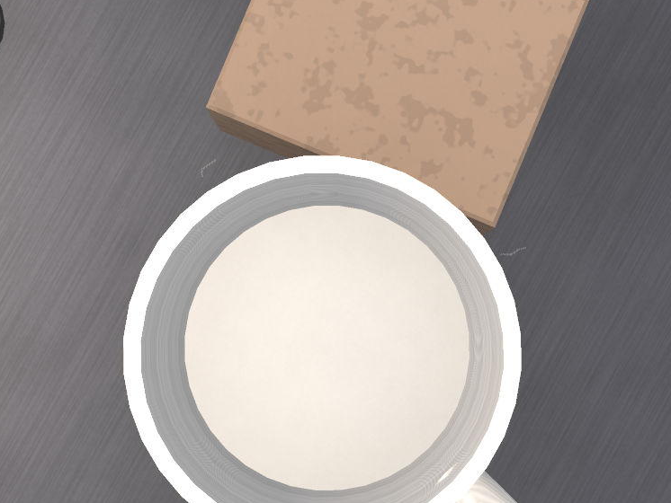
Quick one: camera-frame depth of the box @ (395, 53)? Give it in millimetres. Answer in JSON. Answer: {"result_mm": 388}
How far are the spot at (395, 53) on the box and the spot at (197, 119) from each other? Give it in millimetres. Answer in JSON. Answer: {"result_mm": 64}
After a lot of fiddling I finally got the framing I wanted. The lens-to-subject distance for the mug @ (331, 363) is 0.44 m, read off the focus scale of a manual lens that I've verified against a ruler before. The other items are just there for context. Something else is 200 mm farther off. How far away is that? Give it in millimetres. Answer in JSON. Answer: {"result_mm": 640}
